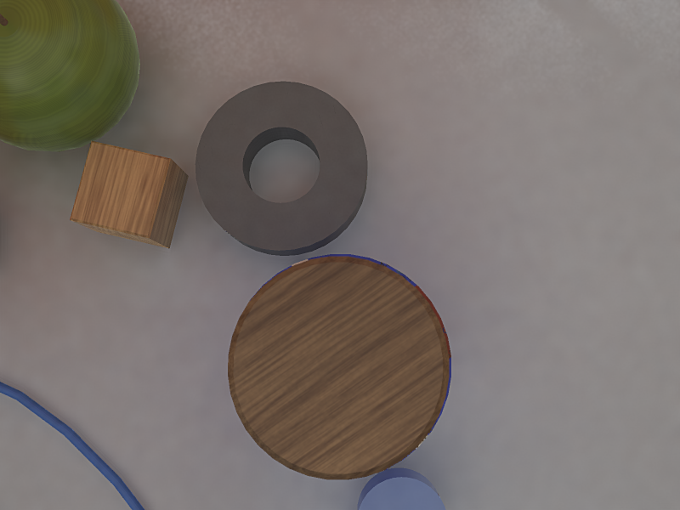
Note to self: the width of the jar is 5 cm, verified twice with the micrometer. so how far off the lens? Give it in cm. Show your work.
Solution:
Real size ~ 5.0 cm (given)
Edge pixels: (228, 367), (450, 367)
Size in the image = 450 - 228 = 222 px
Focal length ~ 760 px
Depth = focal length * real size / size in the image = 760 * 5.0 / 222 = 17.1 cm
